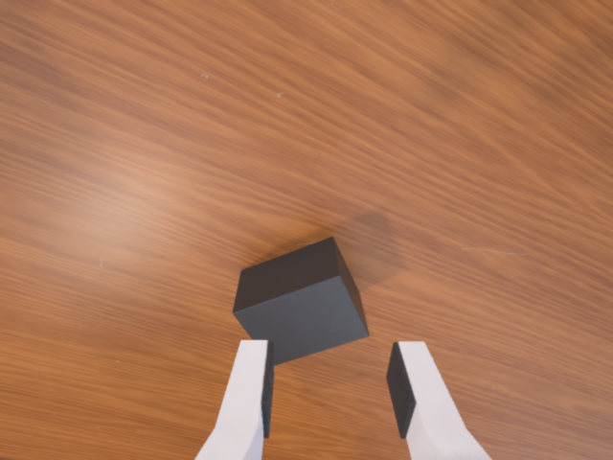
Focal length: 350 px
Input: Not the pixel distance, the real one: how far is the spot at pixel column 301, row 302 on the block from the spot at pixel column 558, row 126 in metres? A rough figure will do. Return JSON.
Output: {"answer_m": 0.15}
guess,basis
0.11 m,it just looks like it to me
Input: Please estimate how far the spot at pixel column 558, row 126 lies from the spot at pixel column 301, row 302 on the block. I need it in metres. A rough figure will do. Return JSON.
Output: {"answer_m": 0.15}
